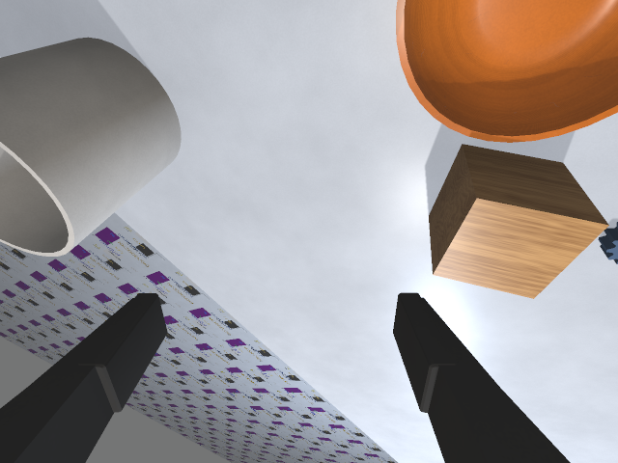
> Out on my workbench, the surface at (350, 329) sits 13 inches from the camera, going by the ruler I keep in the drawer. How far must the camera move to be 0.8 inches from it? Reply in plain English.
It works out to 12.2 inches.
